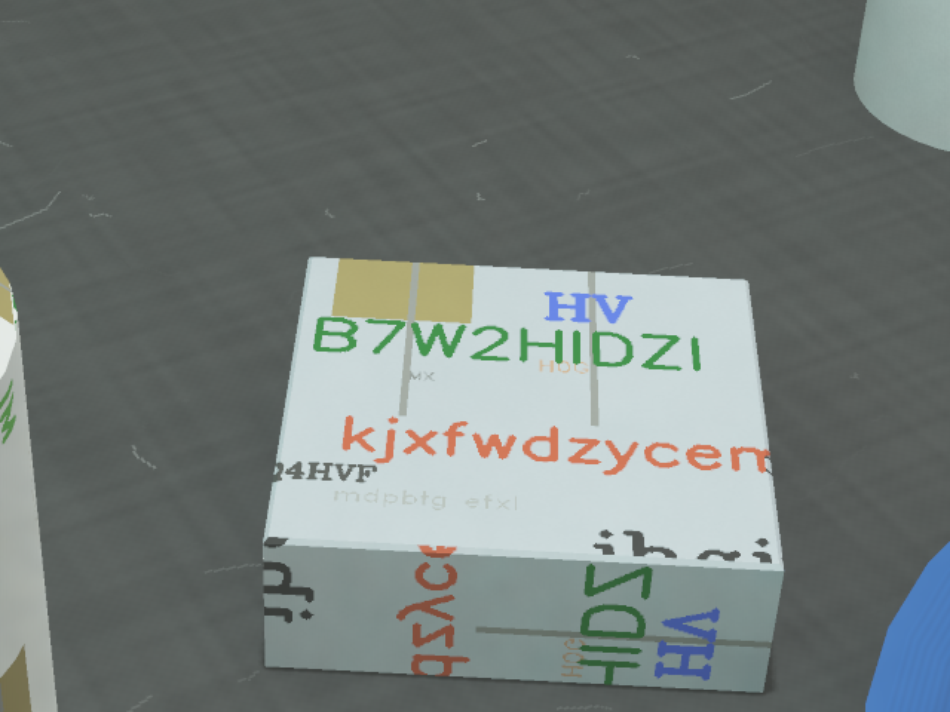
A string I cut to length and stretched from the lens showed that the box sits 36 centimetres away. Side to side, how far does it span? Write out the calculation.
Depth ≈ 36.0 cm, as given
Endpoints: (276, 461), (773, 487)
Size in pixels = √((773 - 276)² + (487 - 461)²) = 498 px
Focal length ≈ 2180 px
Physical size = depth · size in pixels / focal length = 36.0 · 498 / 2180 = 8.2 cm
